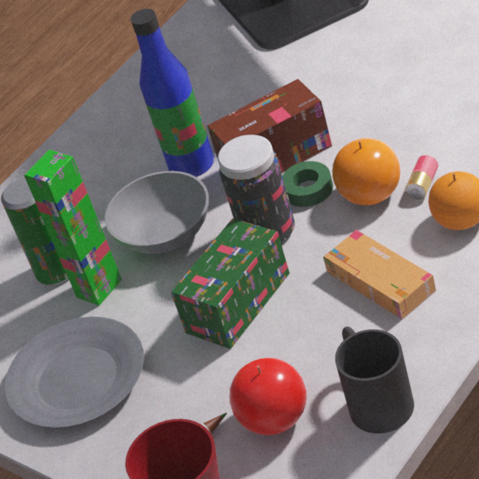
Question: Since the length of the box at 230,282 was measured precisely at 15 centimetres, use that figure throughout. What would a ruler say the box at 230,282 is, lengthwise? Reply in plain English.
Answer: Based on your figure, 15 centimetres.

